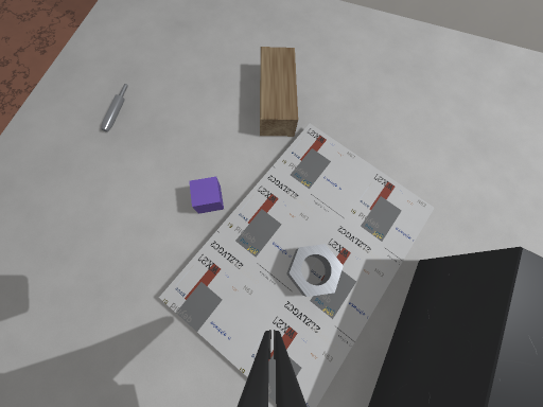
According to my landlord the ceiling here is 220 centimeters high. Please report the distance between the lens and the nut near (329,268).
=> 21 centimeters
